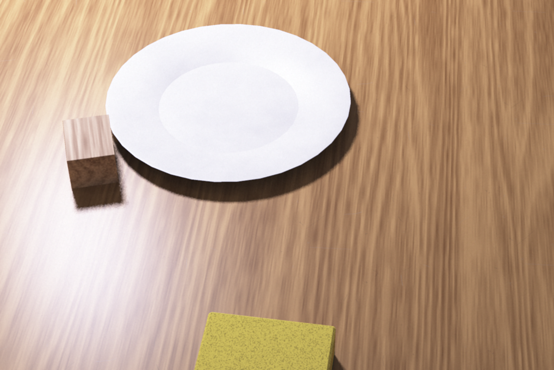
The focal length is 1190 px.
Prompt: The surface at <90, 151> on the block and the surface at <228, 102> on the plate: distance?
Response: Approximately 0.171 m

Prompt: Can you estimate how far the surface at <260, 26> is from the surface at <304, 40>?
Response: Approximately 0.054 m

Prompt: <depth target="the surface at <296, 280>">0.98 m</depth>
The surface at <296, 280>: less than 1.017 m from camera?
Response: Yes

